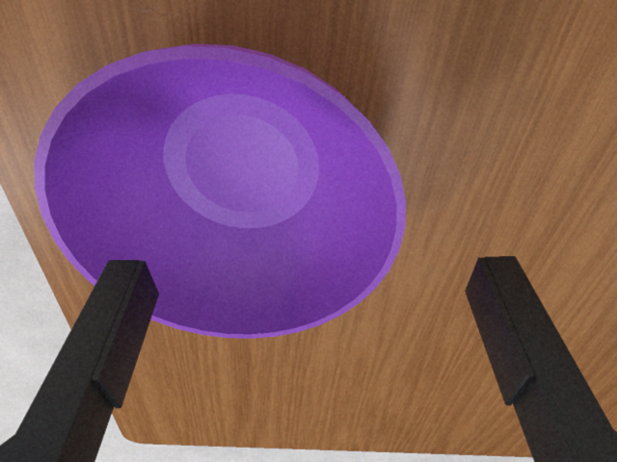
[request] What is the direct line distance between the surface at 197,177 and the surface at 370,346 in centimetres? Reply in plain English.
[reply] The surface at 197,177 and the surface at 370,346 are 16.1 cm apart.
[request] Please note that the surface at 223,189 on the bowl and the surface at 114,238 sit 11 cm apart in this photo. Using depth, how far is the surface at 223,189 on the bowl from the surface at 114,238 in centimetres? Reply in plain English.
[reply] Between the surface at 223,189 on the bowl and the surface at 114,238, the distance is 11 cm.
